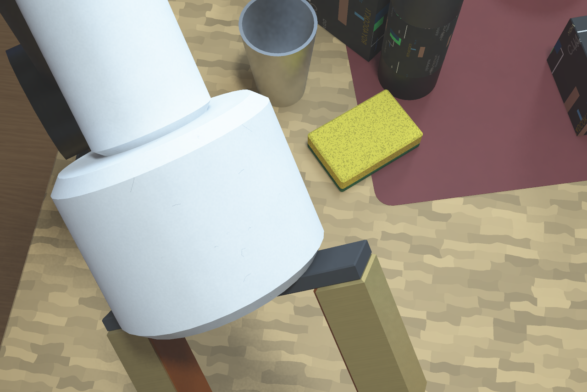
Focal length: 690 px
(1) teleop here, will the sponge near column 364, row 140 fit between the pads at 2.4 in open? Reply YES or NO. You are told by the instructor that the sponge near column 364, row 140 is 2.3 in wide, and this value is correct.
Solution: YES
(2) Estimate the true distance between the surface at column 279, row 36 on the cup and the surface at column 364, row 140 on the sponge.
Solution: 4.7 in
